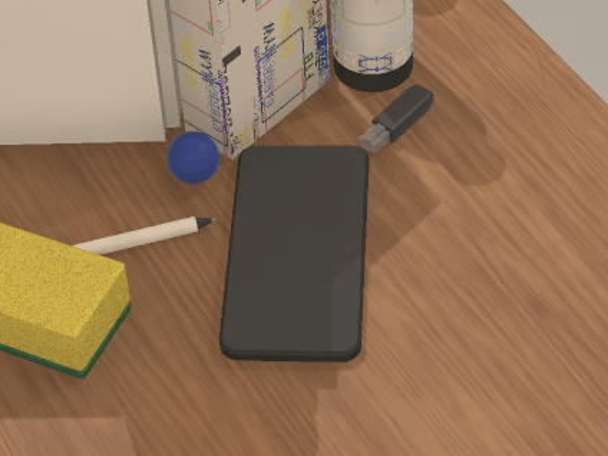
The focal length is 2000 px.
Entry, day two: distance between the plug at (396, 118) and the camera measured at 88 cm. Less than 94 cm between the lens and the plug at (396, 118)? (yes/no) Yes.
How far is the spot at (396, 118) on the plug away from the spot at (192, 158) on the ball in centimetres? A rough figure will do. 9 cm
